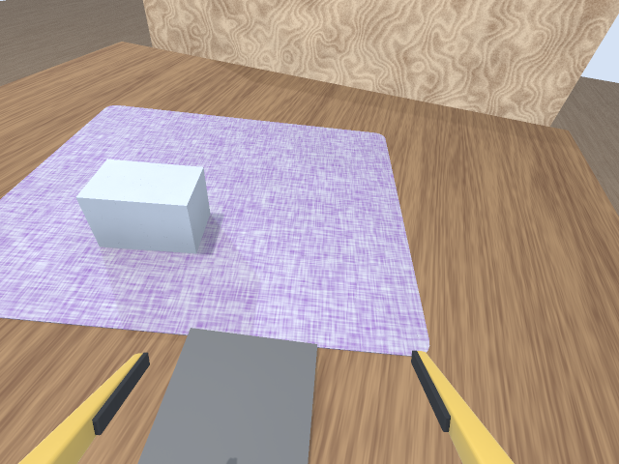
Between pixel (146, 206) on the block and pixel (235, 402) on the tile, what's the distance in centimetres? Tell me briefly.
~14.7 cm
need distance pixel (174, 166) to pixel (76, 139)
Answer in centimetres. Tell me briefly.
Close to 19.4 cm.
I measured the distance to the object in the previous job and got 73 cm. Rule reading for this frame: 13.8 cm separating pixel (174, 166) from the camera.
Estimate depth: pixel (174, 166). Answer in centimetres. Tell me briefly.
13.8 cm from the camera.
